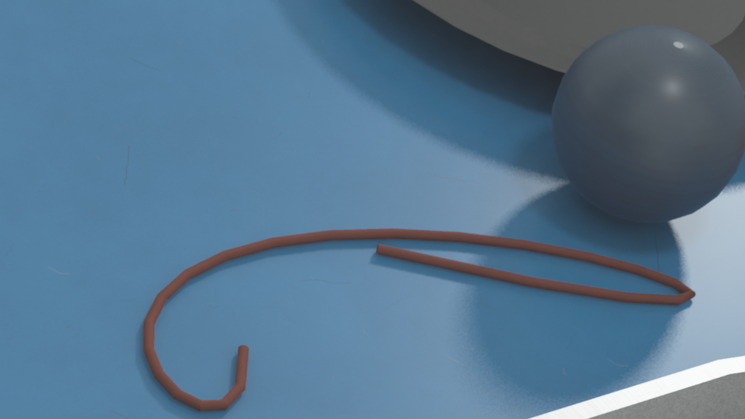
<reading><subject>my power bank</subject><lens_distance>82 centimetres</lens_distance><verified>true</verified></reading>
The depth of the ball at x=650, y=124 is 102.8 centimetres.
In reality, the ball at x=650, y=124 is 6.5 centimetres wide.
